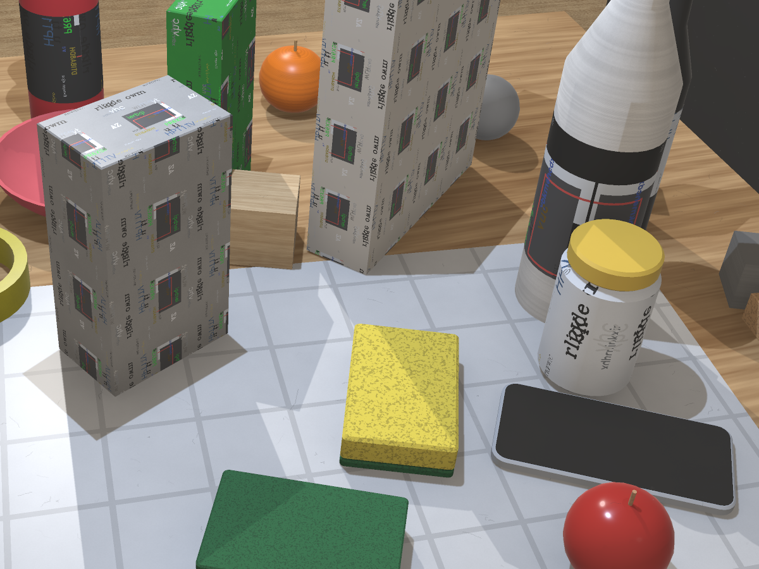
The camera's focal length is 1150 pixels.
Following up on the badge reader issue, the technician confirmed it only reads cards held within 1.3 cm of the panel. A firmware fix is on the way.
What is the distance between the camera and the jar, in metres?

0.716 meters

